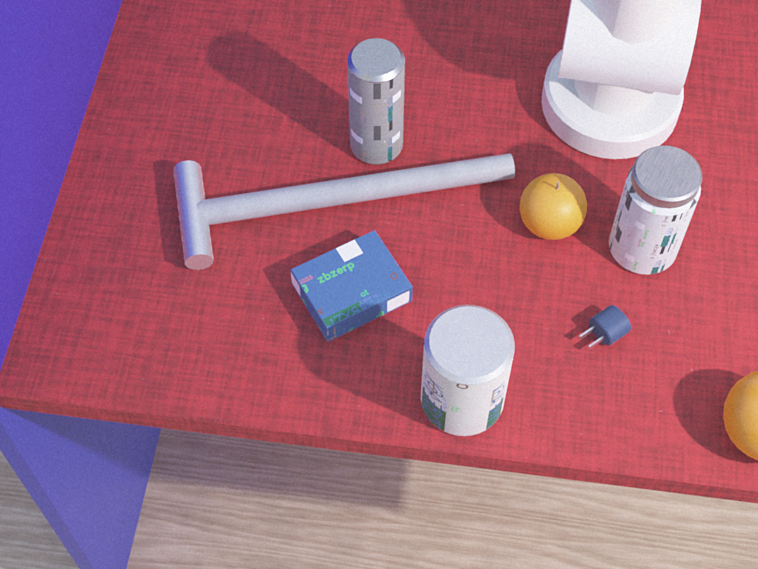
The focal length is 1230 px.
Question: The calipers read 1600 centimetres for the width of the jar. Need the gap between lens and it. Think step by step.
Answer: 1600 centimetres can't be right, so I'll go by the picture.
True size ≈ 6.3 cm
Endpoints: (621, 198), (689, 221)
Size in the image = √((689 - 621)² + (221 - 198)²) = 72 px
Distance = focal length × true size / size in the image = 1230 × 6.3 / 72 = 107.6 cm
